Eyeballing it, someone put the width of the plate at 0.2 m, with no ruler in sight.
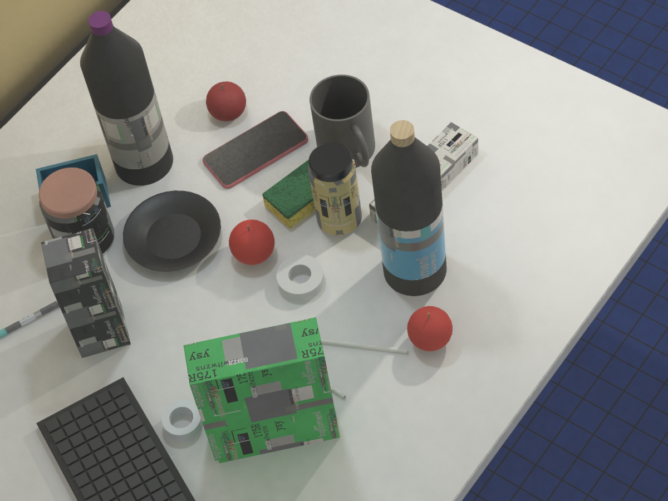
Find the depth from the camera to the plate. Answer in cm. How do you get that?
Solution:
Actual size ≈ 13.9 cm
Edge pixels: (123, 231), (220, 231)
Size in the image = 220 − 123 = 97 px
Focal length ≈ 1610 px
Distance = focal length × actual size ÷ size in the image = 1610 × 13.9 ÷ 97 = 230.7 cm
